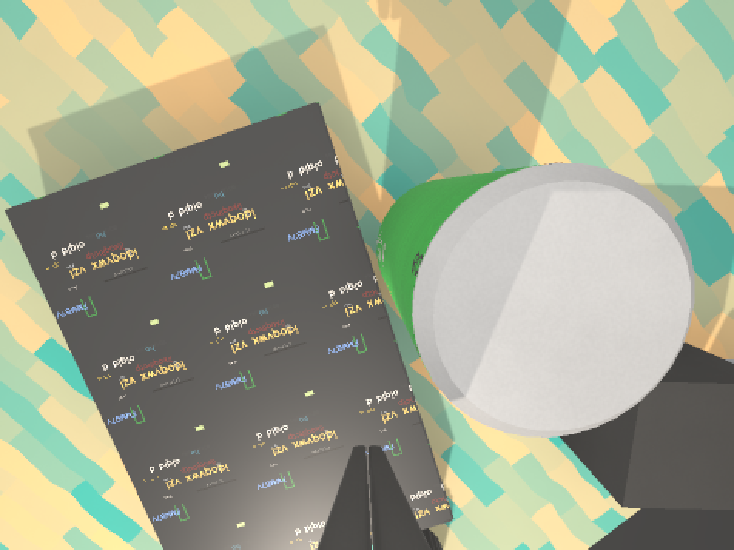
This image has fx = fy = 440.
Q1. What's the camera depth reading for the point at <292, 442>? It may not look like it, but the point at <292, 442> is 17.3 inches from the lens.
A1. 17.3 inches.

